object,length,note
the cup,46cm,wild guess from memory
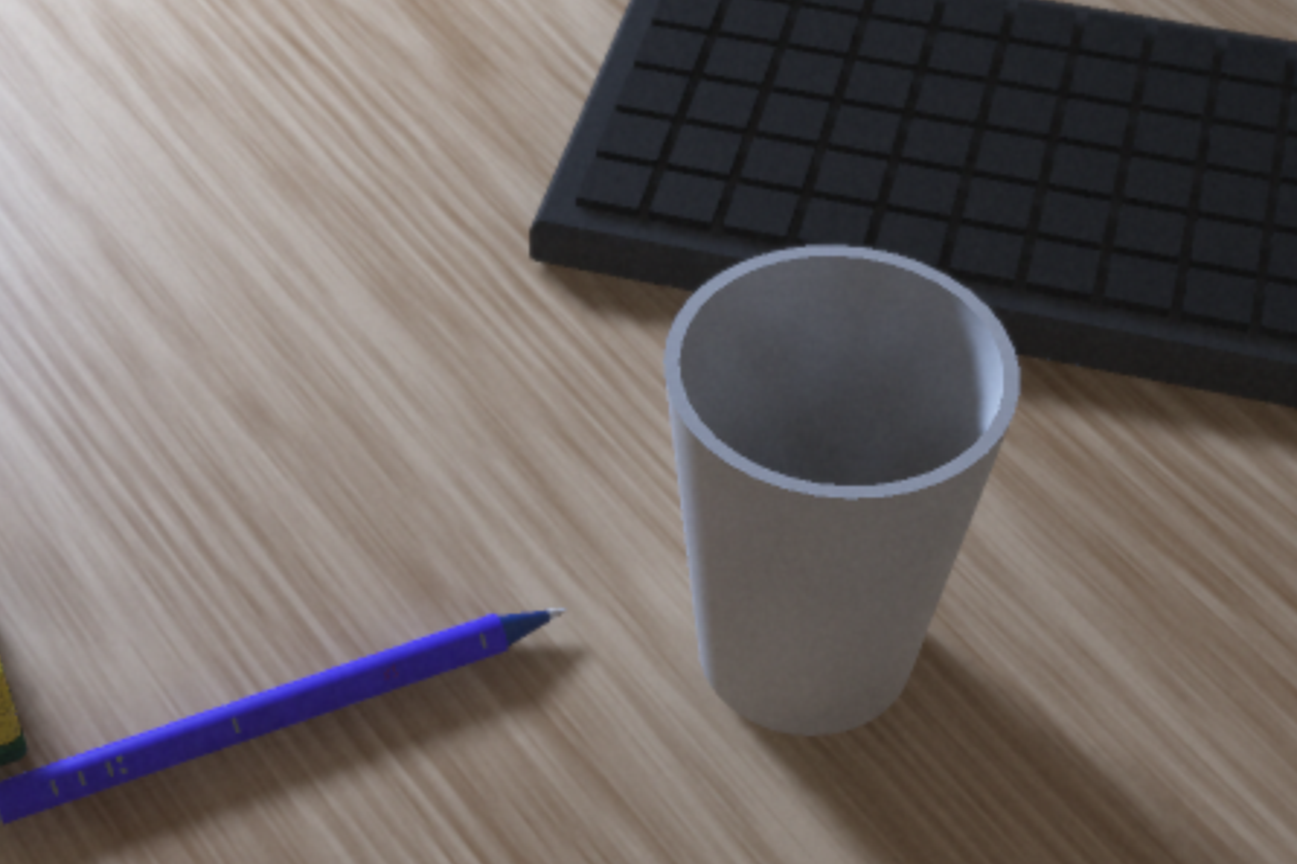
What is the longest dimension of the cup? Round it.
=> It's about 10cm long.
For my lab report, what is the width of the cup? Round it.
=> Around 6cm across.
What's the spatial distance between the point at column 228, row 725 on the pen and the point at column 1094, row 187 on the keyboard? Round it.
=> I get 26cm.
